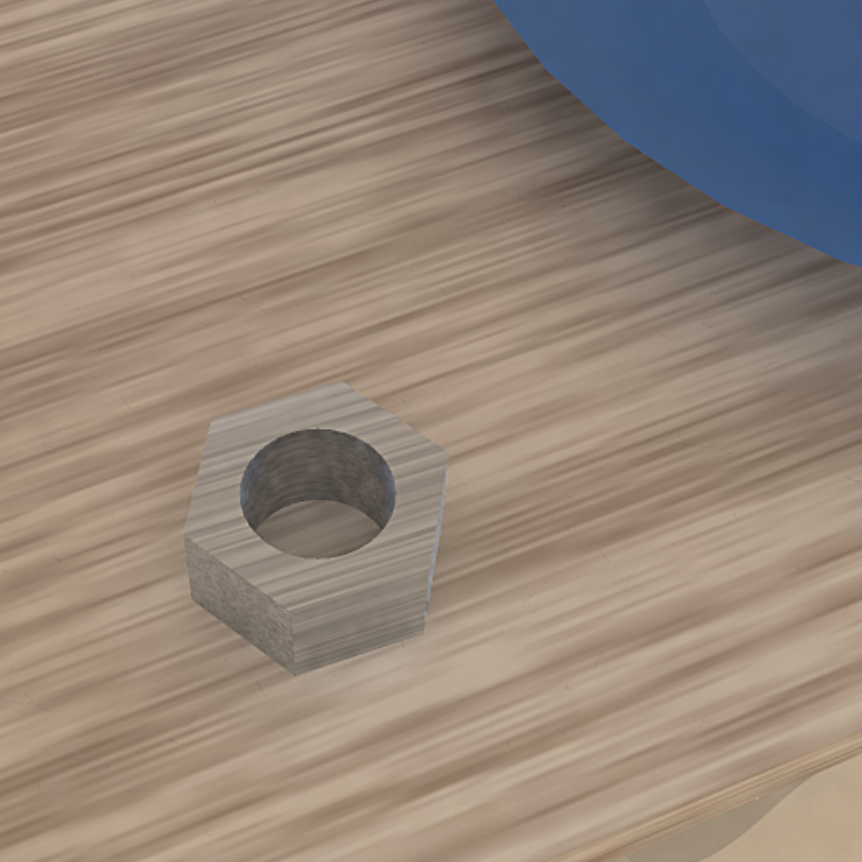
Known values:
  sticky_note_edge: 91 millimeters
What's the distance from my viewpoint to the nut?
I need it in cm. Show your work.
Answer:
Actual span ≈ 3.3 cm
Edge pixels: (189, 507), (437, 548)
Span in pixels = √((437 − 189)² + (548 − 507)²) = 251 px
Focal length ≈ 1740 px
Depth = focal length × actual span ÷ span in pixels = 1740 × 3.3 ÷ 251 = 22.9 cm
